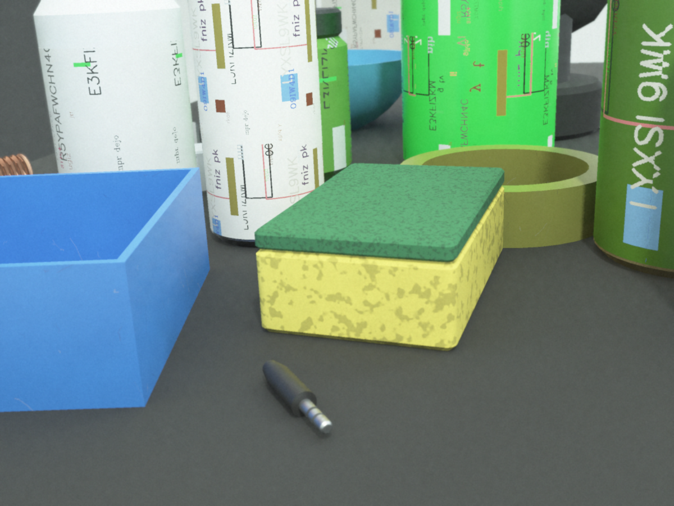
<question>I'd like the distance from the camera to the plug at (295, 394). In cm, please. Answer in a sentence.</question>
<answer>The depth of the plug at (295, 394) is 20.8 cm.</answer>
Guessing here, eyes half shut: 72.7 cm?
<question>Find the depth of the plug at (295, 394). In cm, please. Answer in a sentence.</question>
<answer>The scene depth at the plug at (295, 394) is 20.8 cm.</answer>
